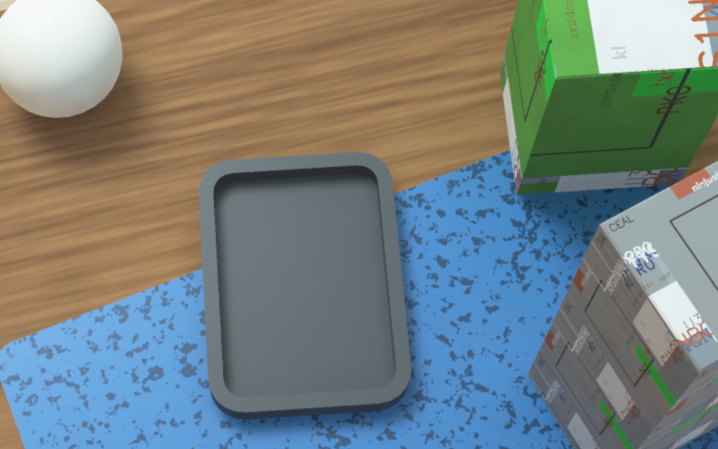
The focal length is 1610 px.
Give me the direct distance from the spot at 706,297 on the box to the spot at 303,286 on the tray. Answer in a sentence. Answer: The straight-line distance between the spot at 706,297 on the box and the spot at 303,286 on the tray is 0.22m.
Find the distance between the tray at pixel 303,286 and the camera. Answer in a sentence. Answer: The distance from the camera to the tray at pixel 303,286 is 0.69m.
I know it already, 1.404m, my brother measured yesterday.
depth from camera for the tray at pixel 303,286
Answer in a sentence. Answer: Measured from the camera, the tray at pixel 303,286 is 1.404m away.
